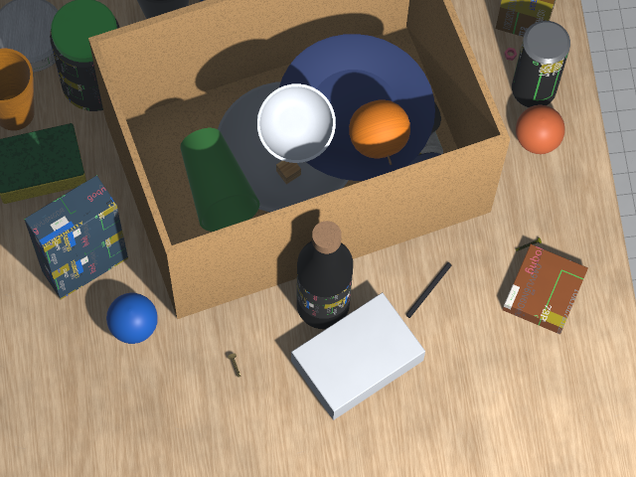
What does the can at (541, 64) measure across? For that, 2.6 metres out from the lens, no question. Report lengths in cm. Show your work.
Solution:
Depth = 260.0 cm, as given
Edge pixels: (518, 59), (562, 70)
Size in the image = sqrt((562 - 518)**2 + (70 - 59)**2) = 45 px
Focal length ~ 2080 px
Actual size = depth * size in the image / focal length = 260.0 * 45 / 2080 = 5.6 cm
